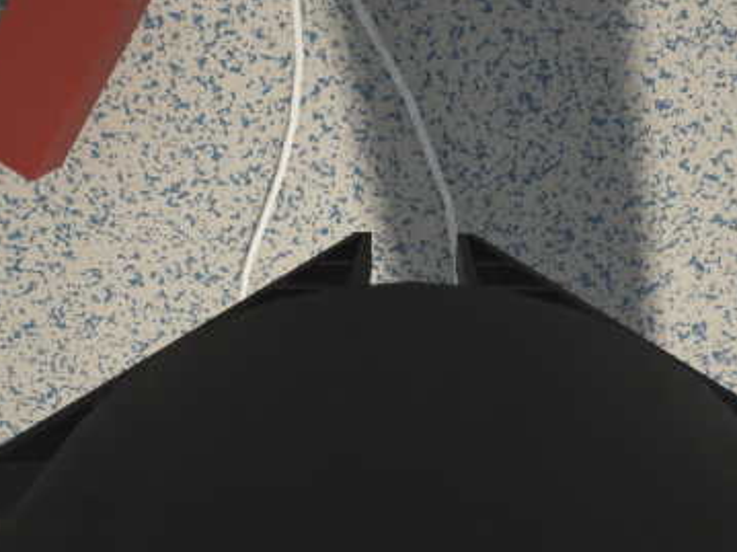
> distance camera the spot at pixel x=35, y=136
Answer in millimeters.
The spot at pixel x=35, y=136 sits 247 millimeters from the camera.
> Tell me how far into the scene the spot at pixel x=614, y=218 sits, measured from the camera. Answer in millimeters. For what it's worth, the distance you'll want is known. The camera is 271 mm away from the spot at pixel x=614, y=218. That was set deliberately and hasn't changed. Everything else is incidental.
Seen from the camera, the spot at pixel x=614, y=218 lies at a depth of 271 millimeters.
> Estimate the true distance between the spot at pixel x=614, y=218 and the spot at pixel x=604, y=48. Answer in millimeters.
Measured in 3D, the distance from the spot at pixel x=614, y=218 to the spot at pixel x=604, y=48 is 60 millimeters.
